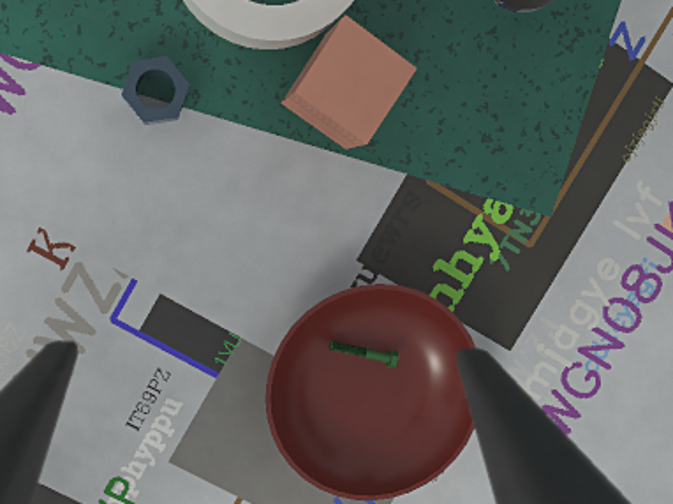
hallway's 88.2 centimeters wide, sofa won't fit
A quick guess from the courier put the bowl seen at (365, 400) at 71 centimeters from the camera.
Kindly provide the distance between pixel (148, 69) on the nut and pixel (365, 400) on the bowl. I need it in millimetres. around 230mm
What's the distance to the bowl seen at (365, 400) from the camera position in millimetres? around 430mm
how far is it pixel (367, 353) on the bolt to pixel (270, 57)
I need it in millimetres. around 180mm
